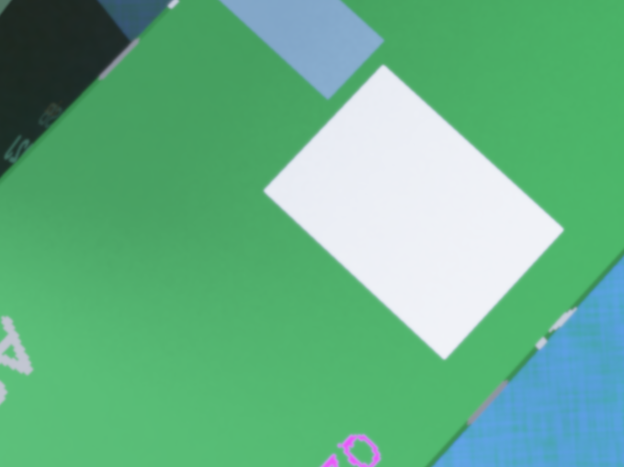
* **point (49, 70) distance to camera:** 26.8 cm
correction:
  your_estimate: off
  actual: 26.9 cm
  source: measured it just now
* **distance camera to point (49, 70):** 26.9 cm
